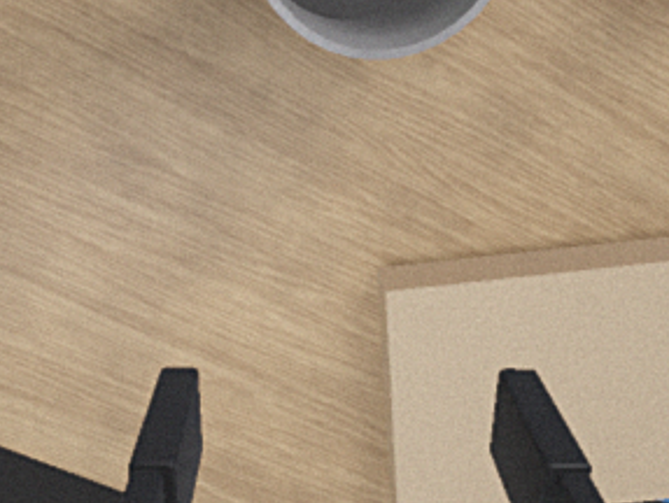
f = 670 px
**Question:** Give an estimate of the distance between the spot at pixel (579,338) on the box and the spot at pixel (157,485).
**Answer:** 29 centimeters

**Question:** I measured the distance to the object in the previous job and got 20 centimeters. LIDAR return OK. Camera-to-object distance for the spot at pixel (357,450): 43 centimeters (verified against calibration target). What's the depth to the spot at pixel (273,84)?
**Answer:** 33 centimeters

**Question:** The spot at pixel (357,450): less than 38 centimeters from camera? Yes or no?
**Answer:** No

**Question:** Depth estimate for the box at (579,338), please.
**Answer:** 37 centimeters

